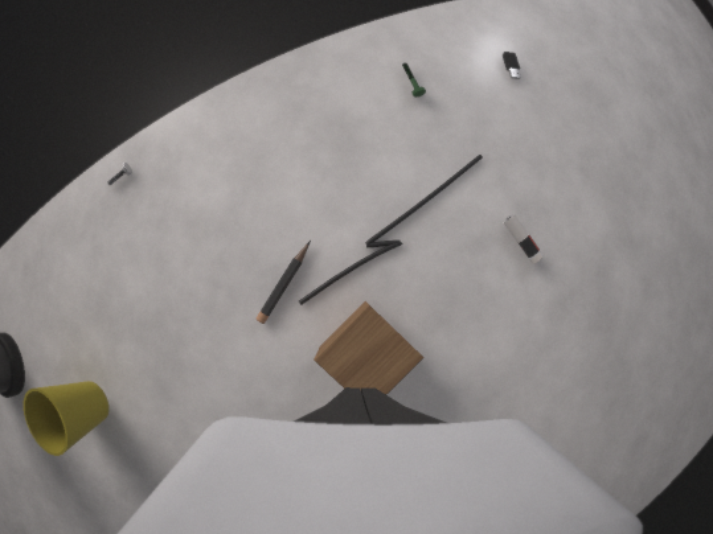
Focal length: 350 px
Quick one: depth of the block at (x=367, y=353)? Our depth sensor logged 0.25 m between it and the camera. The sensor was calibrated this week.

0.25 m.

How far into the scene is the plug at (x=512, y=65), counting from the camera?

0.317 m.

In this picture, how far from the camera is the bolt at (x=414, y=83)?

0.312 m.

